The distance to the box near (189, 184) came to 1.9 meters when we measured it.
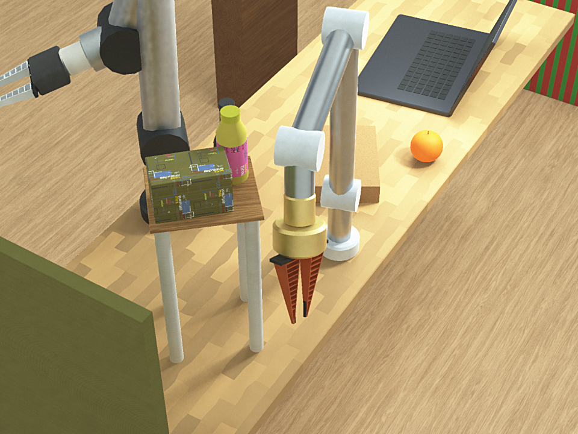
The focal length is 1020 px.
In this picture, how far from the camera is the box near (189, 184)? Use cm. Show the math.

Depth ≈ 190.0 cm (from the question)
There's nothing to calculate: the depth is 190.0 cm.
